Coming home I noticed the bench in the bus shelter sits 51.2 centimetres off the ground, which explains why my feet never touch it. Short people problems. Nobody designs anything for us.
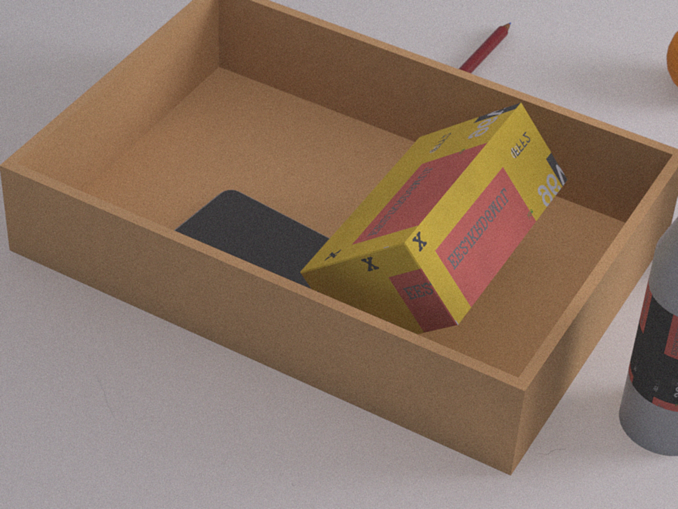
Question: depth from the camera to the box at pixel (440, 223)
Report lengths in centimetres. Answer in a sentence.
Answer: That's 105.2 centimetres.

